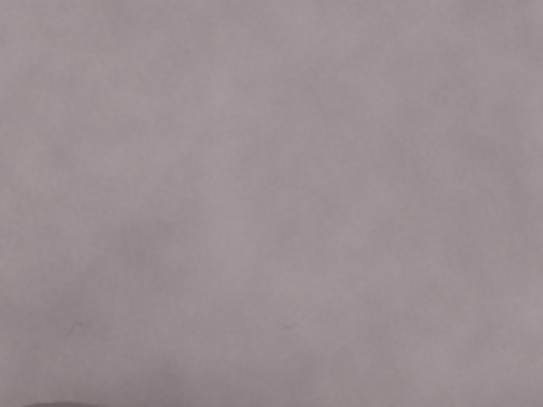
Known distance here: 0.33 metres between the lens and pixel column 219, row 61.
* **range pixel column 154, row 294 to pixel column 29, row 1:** 0.09 metres.
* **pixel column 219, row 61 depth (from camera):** 0.33 metres.
